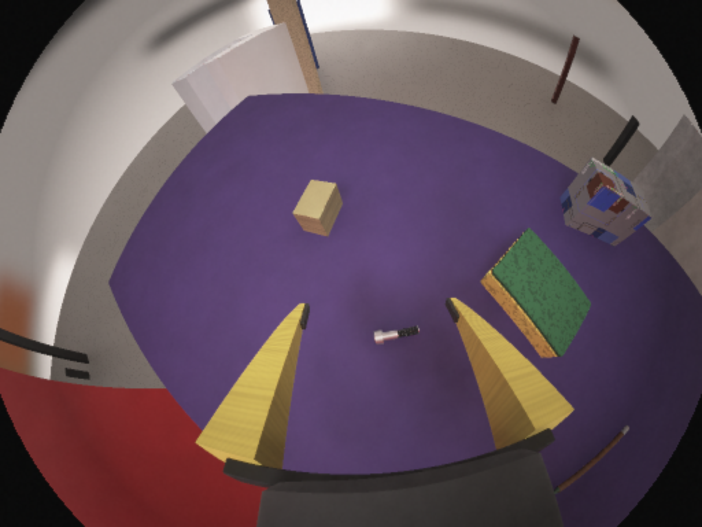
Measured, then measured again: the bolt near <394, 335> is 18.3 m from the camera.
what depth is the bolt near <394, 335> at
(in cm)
About 18.3 cm, going by the photo. Is 18.3 m a typo?

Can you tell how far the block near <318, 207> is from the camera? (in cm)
21 cm

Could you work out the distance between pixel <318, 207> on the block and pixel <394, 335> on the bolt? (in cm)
13.1 cm

